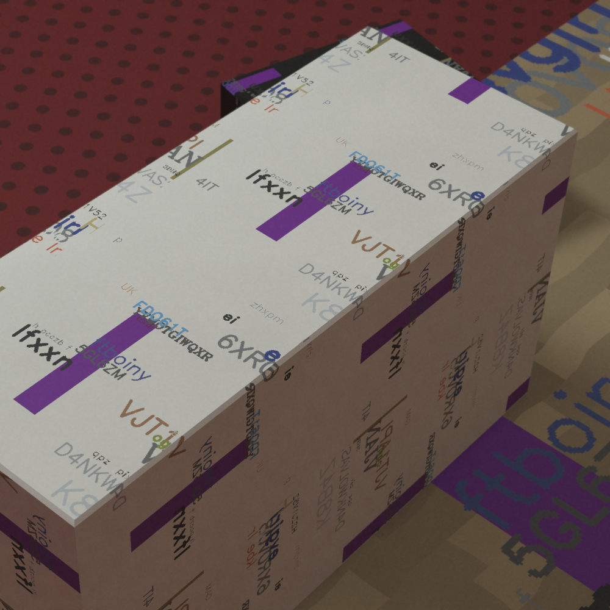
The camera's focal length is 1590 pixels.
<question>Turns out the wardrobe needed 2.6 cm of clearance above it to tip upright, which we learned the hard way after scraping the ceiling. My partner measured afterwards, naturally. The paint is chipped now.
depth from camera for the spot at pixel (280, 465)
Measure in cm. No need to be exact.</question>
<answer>~34 cm</answer>
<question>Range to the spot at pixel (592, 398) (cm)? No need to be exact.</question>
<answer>~44 cm</answer>
